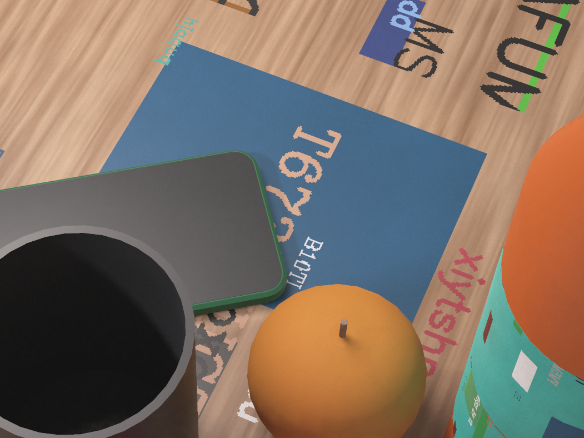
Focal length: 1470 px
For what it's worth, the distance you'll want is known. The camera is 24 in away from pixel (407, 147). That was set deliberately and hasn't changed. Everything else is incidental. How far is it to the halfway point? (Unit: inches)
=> 12 in
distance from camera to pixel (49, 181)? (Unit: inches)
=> 23.1 in
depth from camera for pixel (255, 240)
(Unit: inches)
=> 22.6 in
